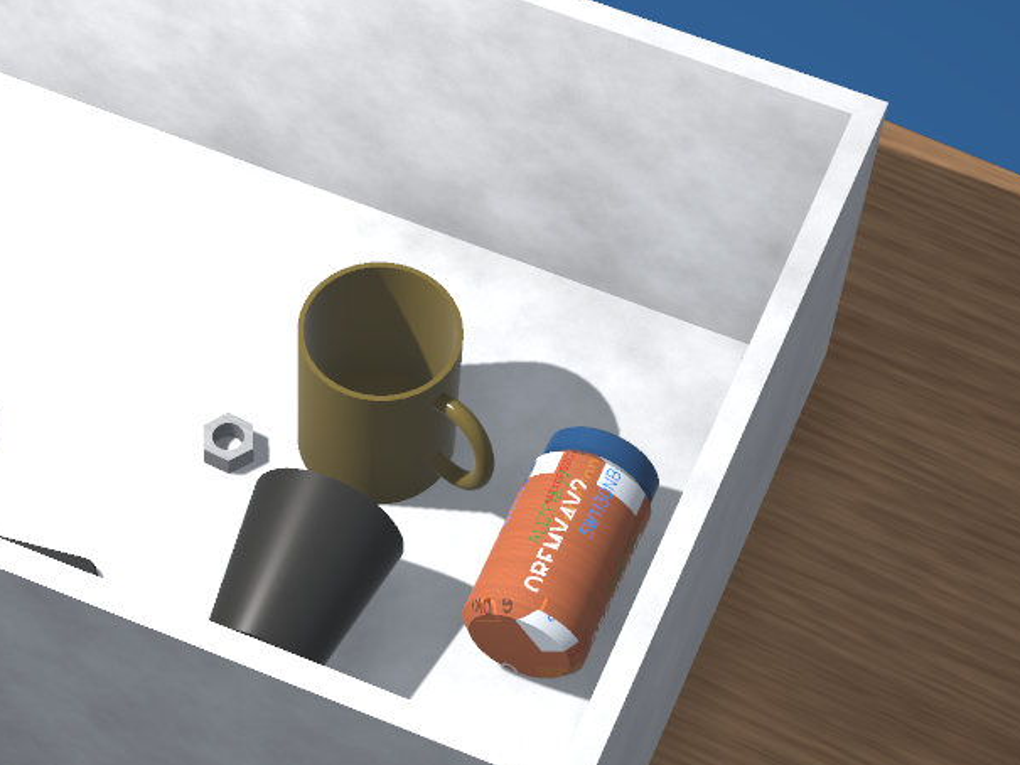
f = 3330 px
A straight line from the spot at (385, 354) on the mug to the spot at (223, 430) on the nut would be 0.09 metres long.
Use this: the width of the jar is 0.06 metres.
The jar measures 0.06 metres across.
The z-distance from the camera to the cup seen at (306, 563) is 1.54 metres.
